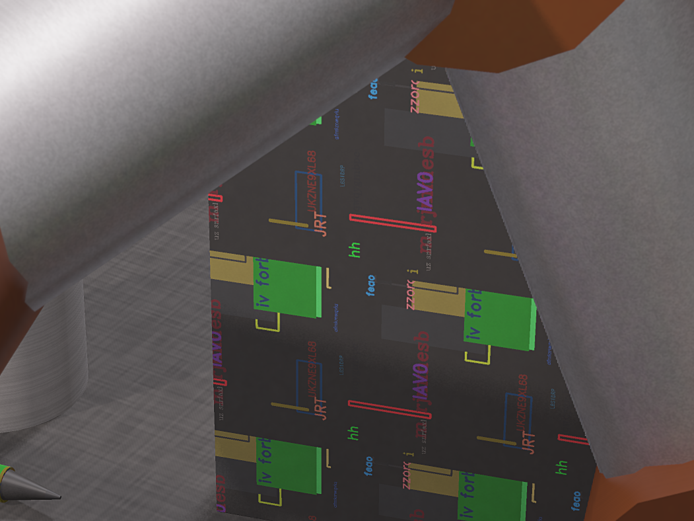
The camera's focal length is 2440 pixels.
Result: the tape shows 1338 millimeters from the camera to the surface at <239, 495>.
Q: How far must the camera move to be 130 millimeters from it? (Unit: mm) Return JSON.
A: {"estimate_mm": 1208}
